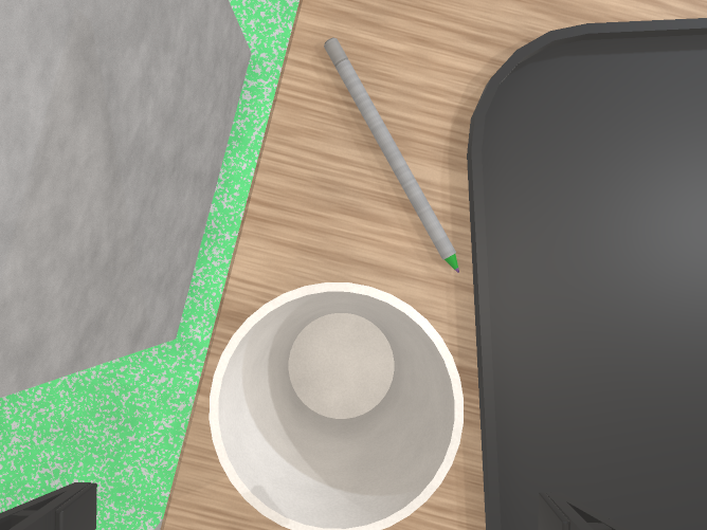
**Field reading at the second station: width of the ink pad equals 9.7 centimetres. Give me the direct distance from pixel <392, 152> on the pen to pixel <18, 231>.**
42 centimetres

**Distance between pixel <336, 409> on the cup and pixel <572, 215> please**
15 centimetres

